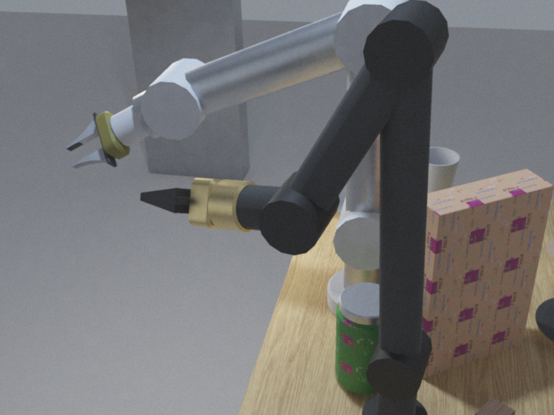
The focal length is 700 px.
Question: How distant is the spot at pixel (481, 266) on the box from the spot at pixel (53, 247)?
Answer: 94.1in

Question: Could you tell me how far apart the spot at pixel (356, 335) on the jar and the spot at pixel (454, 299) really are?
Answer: 5.9in

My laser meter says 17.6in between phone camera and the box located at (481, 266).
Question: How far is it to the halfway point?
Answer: 8.8in

